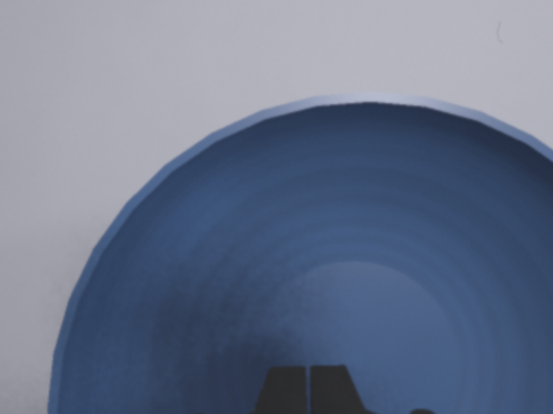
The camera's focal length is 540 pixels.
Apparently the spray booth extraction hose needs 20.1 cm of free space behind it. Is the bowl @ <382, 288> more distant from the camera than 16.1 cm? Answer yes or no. yes
